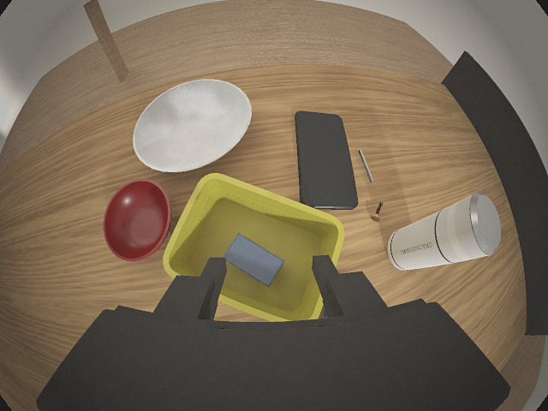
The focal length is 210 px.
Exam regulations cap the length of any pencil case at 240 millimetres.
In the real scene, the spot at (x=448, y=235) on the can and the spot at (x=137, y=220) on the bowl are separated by 321 millimetres, point to point.
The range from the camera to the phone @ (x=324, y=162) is 249 millimetres.
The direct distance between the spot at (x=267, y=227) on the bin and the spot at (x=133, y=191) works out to 168 millimetres.
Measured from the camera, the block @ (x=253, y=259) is 180 millimetres away.
